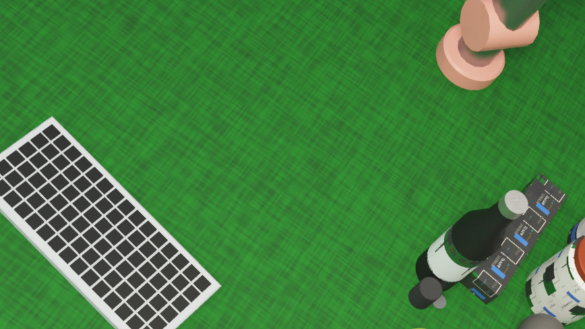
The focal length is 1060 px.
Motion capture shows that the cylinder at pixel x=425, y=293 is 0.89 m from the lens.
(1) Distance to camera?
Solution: 0.89 m
